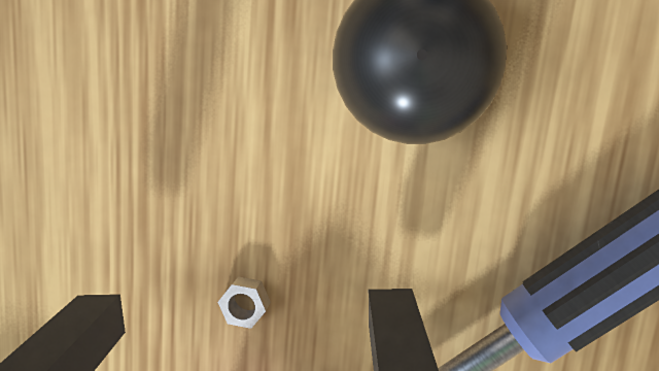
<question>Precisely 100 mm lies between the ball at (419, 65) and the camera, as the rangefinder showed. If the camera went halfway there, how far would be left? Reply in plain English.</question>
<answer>That comes to 50 mm.</answer>
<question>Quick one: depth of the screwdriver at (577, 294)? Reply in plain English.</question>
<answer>125 mm.</answer>
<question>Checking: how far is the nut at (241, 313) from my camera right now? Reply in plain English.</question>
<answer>It's 156 mm away.</answer>
